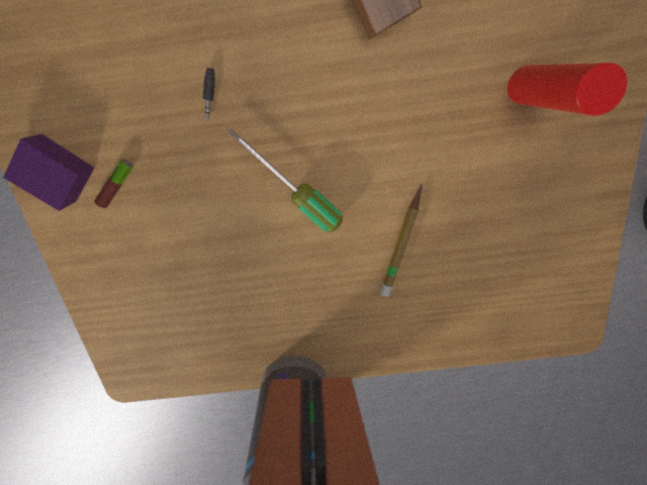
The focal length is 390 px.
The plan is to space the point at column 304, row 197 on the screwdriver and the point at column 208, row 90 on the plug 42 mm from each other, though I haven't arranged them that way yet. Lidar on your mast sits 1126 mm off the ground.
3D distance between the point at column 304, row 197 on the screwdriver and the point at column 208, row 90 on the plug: 103 mm
